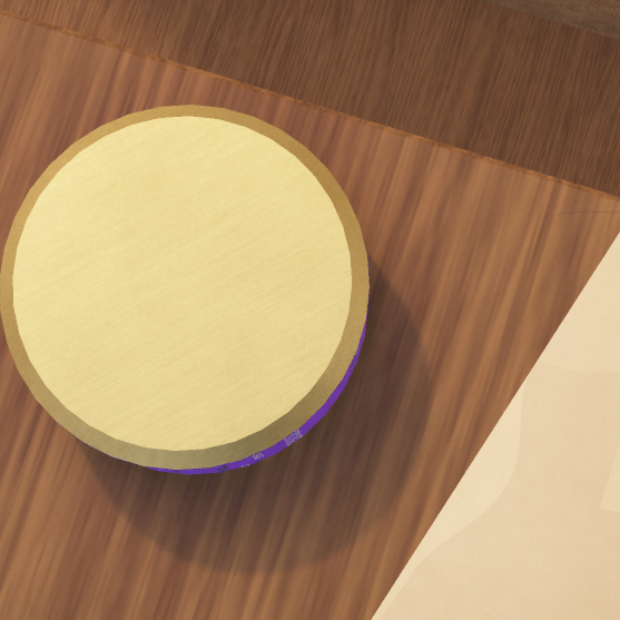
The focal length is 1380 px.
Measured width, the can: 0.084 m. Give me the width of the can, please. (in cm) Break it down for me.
Real size ~ 8.4 cm (as stated)
So the width is 8.4 cm.
